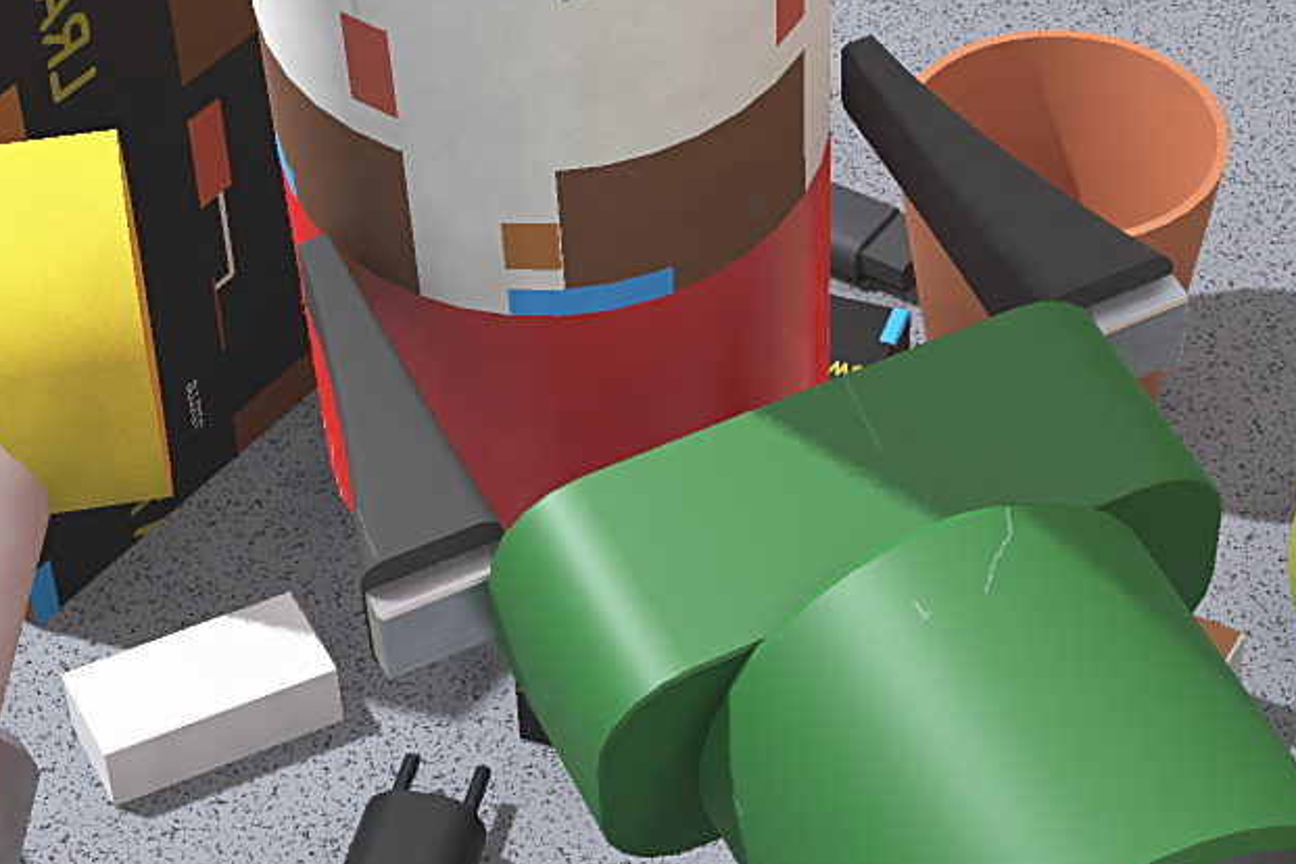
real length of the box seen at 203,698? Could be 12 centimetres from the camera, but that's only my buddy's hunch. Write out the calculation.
Distance from the camera ≈ 95.4 cm
Opposite edges: (81, 742), (325, 651)
Size in pixels = √((325 − 81)² + (742 − 651)²) = 260 px
Focal length ≈ 3710 px
True size = distance from the camera × size in pixels / focal length = 95.4 × 260 / 3710 = 6.7 cm
